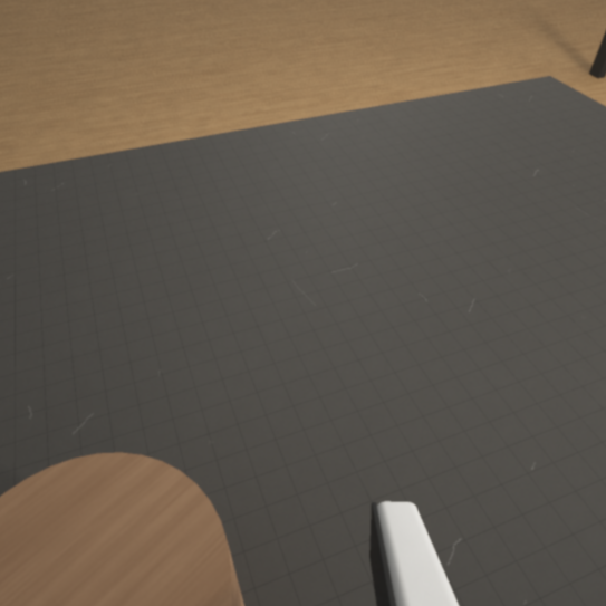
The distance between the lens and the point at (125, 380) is 18.4 cm.
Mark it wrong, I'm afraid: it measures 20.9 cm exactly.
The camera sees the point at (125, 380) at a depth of 20.9 cm.
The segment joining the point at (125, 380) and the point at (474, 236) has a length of 19.1 cm.
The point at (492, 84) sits 274.2 cm from the camera.
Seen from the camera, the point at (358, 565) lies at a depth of 16 cm.
